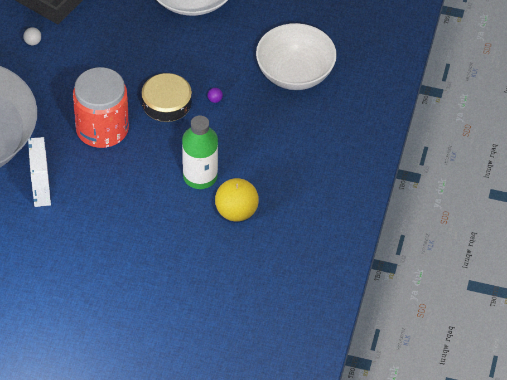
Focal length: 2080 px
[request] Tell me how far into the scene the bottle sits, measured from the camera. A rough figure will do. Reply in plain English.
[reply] Relative to the camera, the bottle sits at a depth of 3.4 meters.
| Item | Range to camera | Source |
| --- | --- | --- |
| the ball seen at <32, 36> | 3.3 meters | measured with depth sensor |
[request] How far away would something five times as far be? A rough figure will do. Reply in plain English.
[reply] That would be 16.5 meters.
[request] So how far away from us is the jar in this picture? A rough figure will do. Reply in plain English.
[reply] The camera sees the jar at a depth of 3.1 meters.
